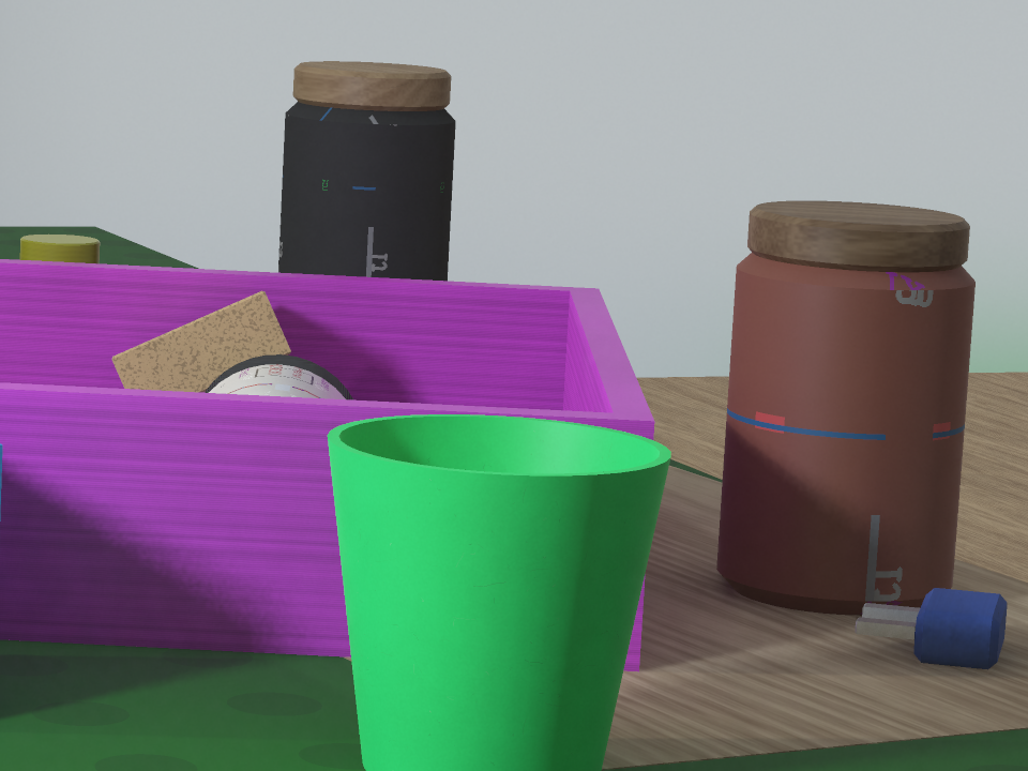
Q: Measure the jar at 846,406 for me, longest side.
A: It's about 13.4 cm long.
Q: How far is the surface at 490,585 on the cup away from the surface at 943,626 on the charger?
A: About 23.7 cm apart.
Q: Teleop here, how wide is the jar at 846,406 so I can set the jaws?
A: 7.6 cm
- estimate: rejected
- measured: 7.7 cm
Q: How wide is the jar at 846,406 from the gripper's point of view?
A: I'll go with the given 7.7 cm.
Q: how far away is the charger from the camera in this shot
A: Depth: 109.6 cm.
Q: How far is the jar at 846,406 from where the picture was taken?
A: 115.1 cm from the camera.
